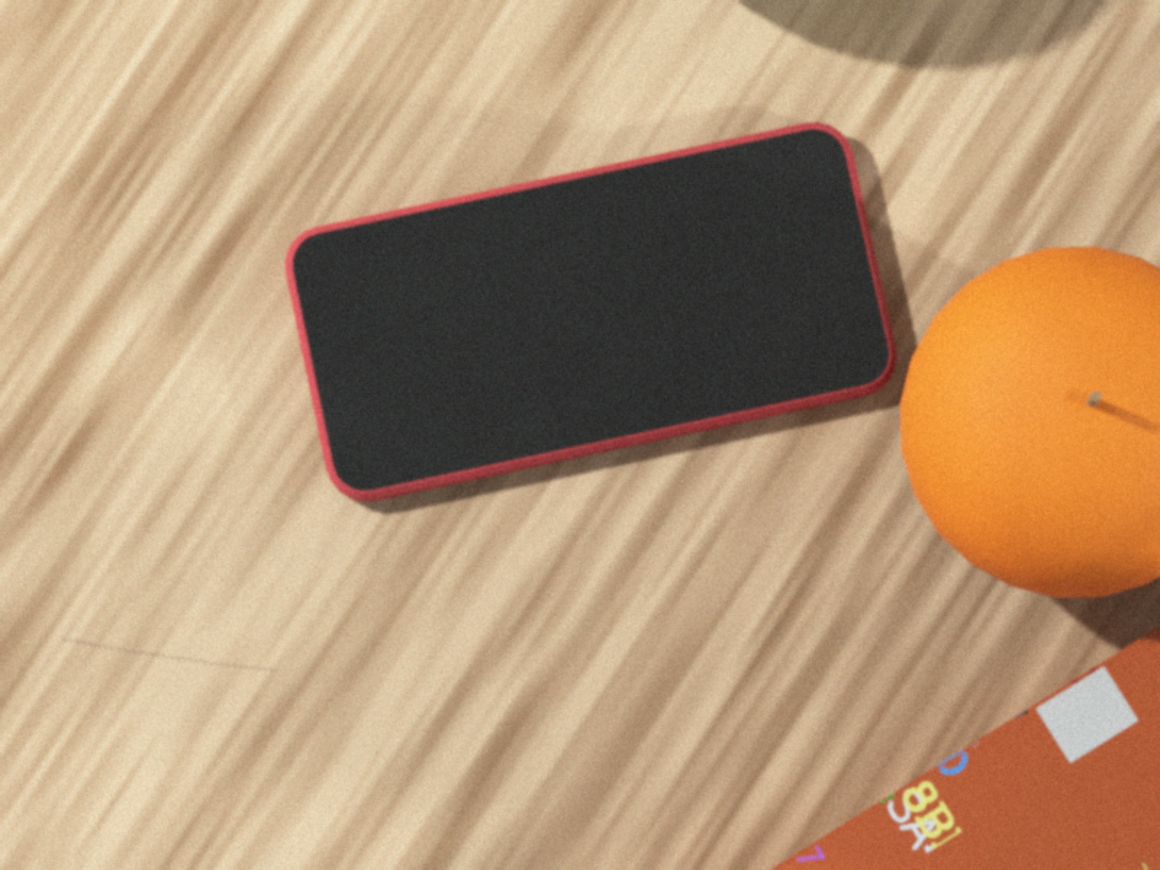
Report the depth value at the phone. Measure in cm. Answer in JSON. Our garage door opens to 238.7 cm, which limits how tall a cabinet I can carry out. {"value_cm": 109.6}
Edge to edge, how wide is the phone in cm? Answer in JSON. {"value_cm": 6.9}
